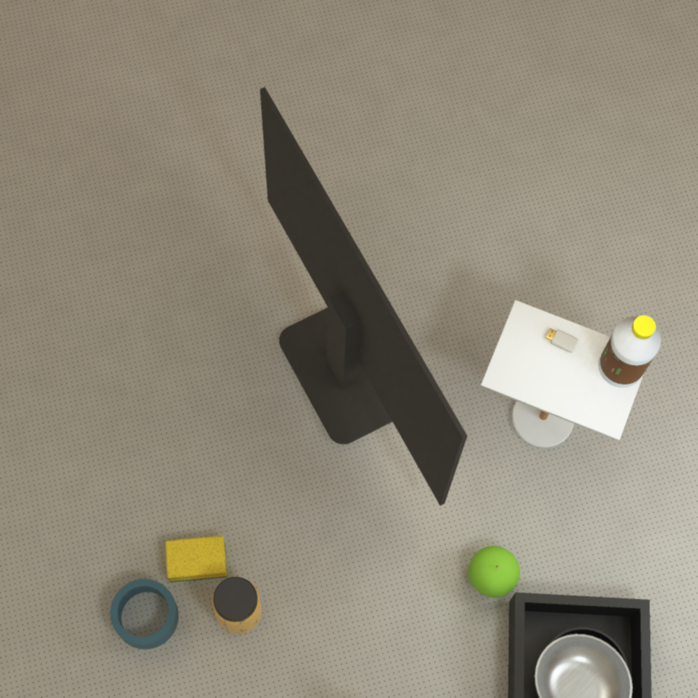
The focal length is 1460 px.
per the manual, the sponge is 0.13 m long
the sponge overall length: 0.13 m.
